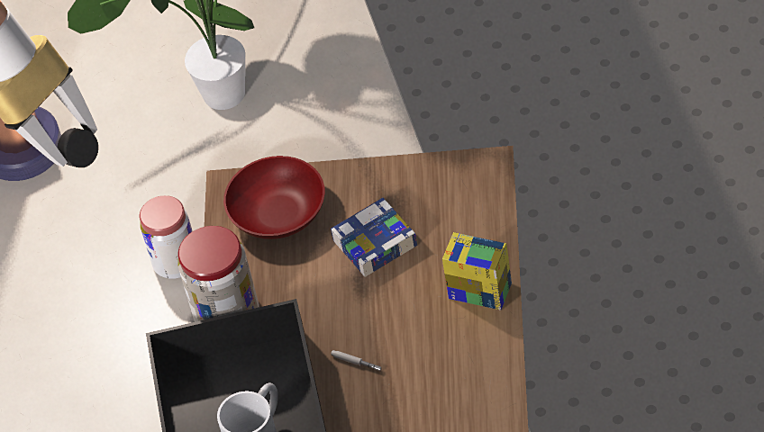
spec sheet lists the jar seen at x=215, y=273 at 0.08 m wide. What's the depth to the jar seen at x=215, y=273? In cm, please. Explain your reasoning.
Physical span ~ 8.0 cm (from the question)
Edge pixels: (182, 279), (247, 262)
Apparent span = sqrt((247 - 182)**2 + (279 - 262)**2) = 67 px
Focal length ~ 2510 px
Distance from the camera = focal length * physical span / apparent span = 2510 * 8.0 / 67 = 299.7 cm
